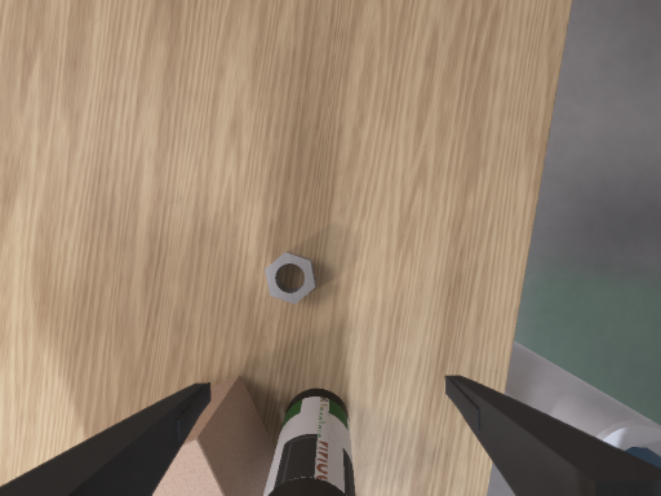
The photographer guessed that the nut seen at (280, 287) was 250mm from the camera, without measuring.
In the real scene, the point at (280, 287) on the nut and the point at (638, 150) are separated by 1450mm, point to point.
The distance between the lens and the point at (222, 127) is 278mm.
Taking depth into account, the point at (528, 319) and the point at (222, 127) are 1230mm apart.
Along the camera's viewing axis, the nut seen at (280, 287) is 268mm out.
